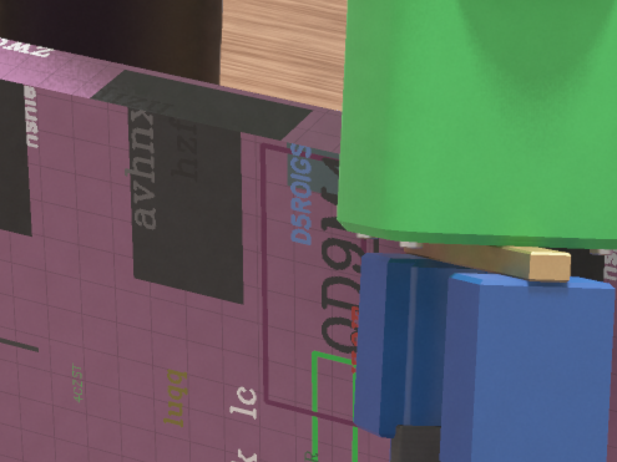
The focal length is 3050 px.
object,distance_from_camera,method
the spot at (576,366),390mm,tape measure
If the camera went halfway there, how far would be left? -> 195mm.
